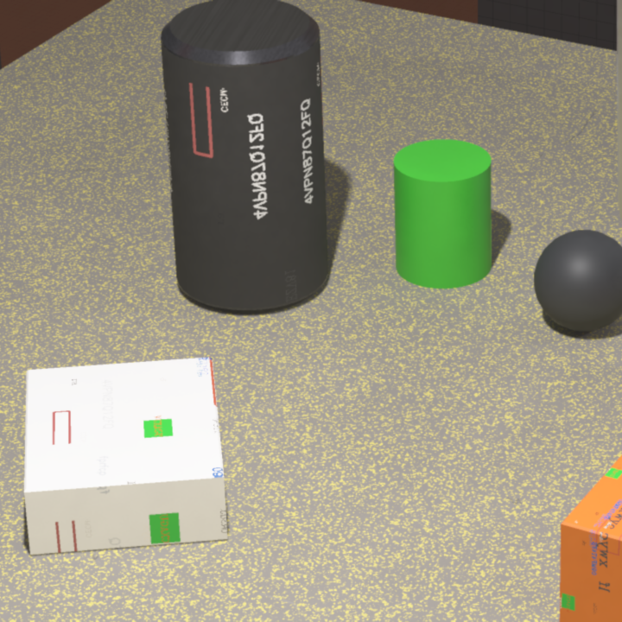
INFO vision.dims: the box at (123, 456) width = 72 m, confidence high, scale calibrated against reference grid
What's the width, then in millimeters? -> It looks closer to 72 millimeters, so I'd double-check that 72 m.
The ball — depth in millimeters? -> approx. 1122 millimeters
